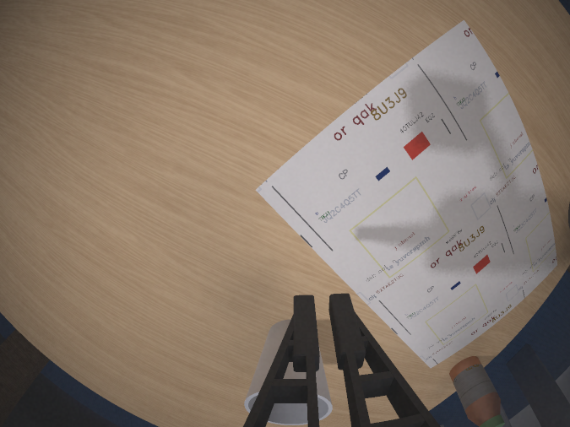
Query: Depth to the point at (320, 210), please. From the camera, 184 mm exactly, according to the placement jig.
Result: It's 184 mm away.
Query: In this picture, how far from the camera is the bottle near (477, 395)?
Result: 188 mm.
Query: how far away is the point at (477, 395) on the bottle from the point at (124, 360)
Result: I get 462 mm.
